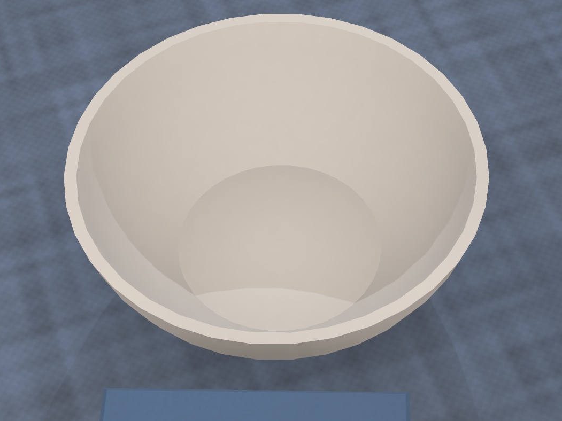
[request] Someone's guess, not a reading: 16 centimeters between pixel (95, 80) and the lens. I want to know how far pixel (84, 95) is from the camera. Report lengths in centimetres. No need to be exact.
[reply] 38 centimeters
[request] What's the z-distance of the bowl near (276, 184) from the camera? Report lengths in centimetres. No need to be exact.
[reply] 36 centimeters
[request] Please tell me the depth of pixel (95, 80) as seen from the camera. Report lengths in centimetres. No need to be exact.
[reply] 39 centimeters
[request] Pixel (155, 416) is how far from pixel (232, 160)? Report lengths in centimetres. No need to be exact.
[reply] 12 centimeters
